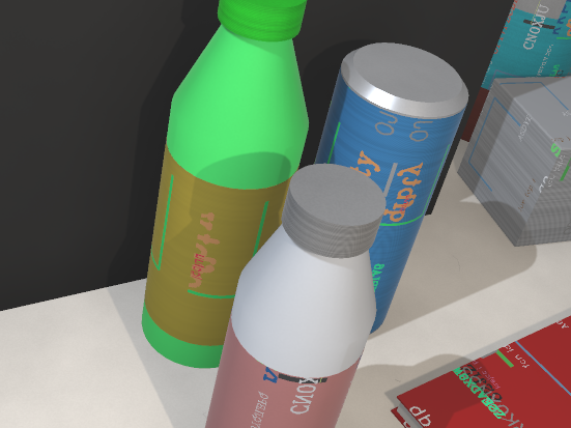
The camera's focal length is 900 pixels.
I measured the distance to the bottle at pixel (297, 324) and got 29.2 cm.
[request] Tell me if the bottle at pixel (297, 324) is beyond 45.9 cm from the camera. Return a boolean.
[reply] false
